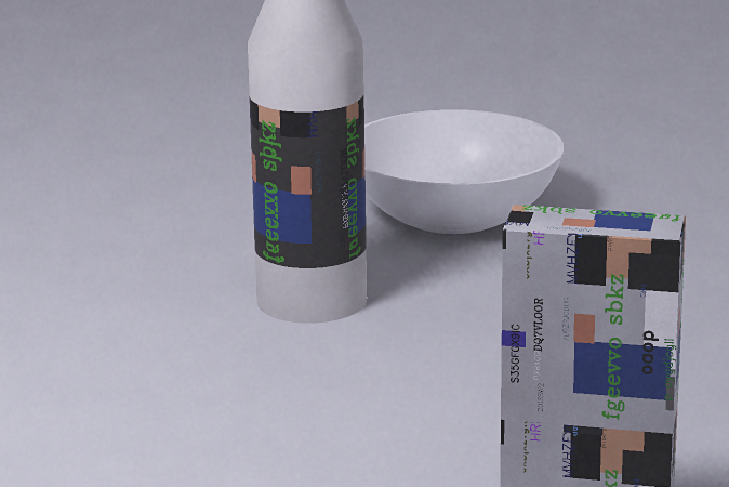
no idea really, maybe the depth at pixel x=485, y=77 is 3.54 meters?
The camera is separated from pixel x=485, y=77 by 1.914 meters.
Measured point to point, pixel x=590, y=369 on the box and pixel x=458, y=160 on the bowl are 0.544 meters apart.
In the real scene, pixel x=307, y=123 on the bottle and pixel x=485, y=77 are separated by 0.568 meters, point to point.
